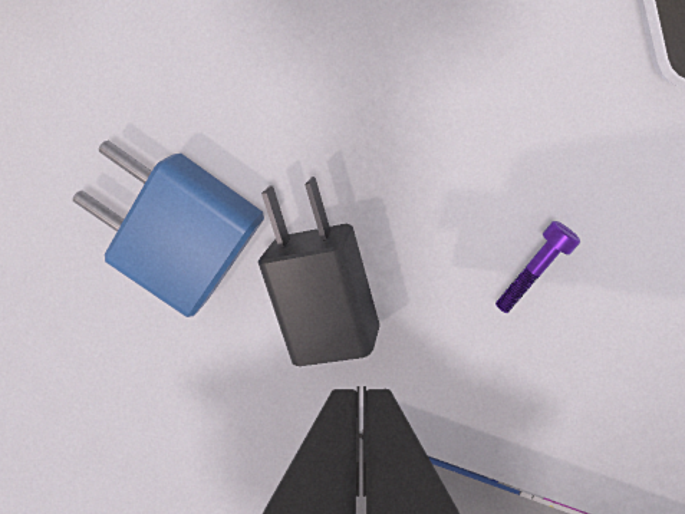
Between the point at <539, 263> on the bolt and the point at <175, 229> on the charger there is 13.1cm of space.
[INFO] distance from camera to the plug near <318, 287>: 20.8cm
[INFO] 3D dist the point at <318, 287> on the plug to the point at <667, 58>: 13.3cm
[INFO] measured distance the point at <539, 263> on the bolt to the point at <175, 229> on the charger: 13.1cm
